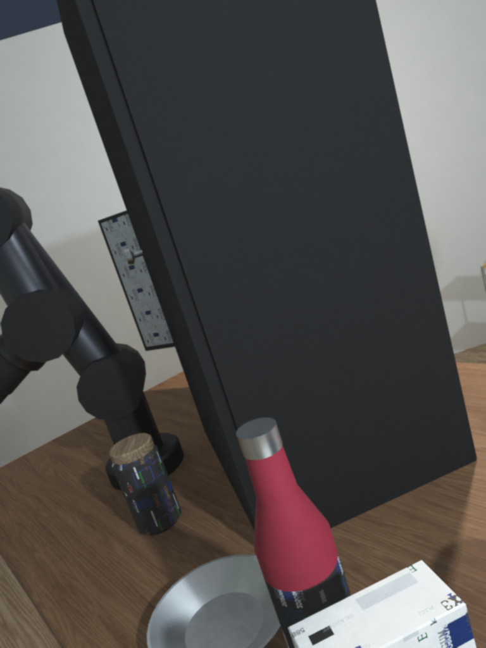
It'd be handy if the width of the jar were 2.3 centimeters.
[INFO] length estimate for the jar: 13.5 centimeters
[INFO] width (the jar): 6.2 centimeters
